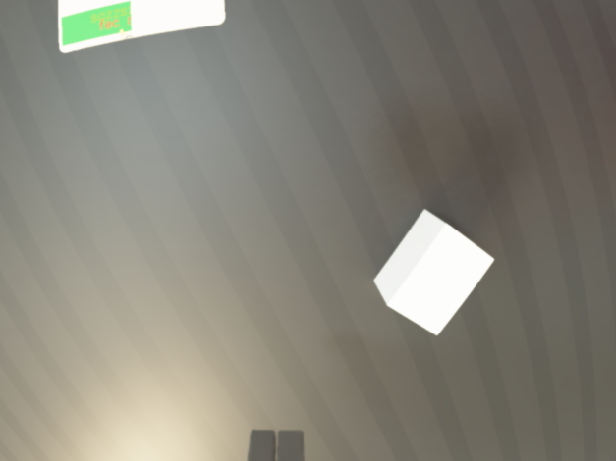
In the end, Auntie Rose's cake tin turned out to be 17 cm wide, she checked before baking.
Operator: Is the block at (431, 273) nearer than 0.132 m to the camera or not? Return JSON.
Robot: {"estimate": false}
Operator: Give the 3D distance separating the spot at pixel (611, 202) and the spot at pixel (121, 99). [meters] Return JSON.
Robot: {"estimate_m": 0.277}
